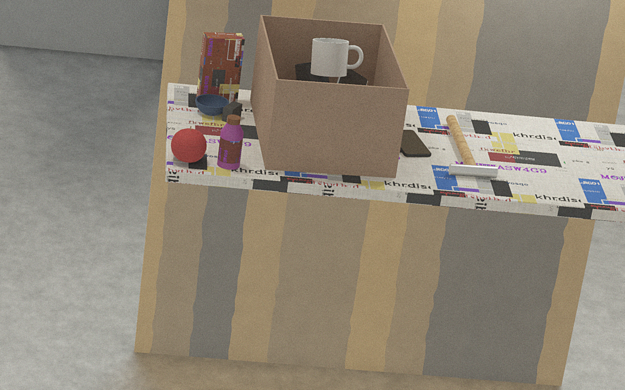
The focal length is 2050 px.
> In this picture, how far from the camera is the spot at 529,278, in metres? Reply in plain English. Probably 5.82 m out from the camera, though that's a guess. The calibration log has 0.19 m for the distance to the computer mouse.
About 5.56 m.
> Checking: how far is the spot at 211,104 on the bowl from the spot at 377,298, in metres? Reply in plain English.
About 0.92 m.
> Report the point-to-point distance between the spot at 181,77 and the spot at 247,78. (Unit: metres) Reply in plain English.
About 0.17 m apart.
